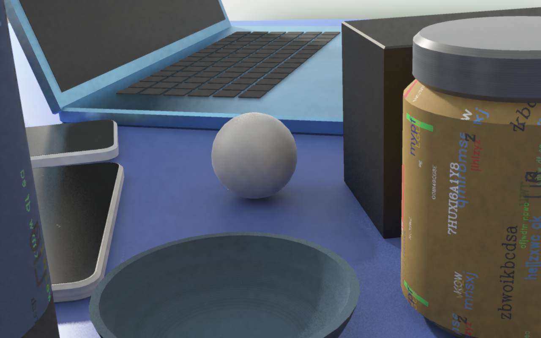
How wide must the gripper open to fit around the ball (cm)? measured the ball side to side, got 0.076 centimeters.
0.076 centimeters can't be right. It looks like about 4.1 centimeters.
